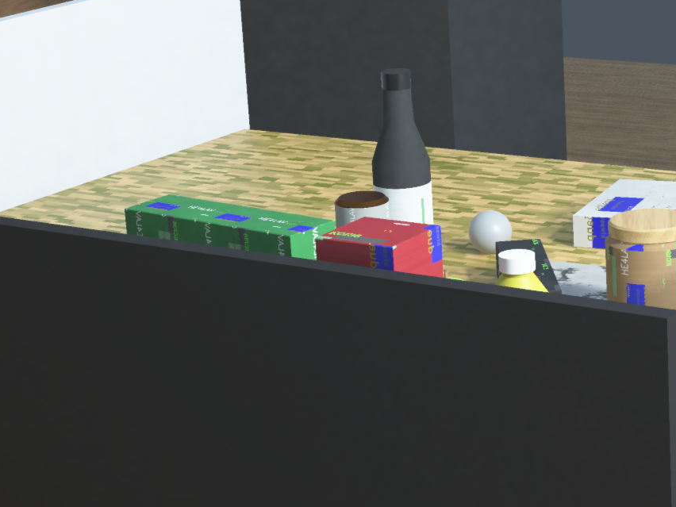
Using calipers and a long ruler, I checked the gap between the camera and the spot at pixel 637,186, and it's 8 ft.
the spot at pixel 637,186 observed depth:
8 ft
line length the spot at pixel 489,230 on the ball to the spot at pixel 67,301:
2 ft
